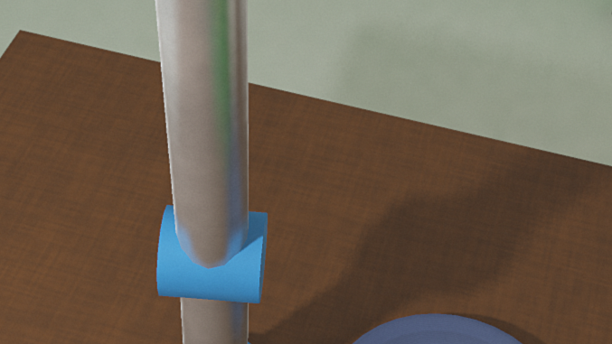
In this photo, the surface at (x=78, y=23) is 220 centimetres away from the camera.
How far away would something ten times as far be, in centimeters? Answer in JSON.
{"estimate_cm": 2200}
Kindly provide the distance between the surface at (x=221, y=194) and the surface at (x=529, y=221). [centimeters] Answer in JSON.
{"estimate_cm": 37.4}
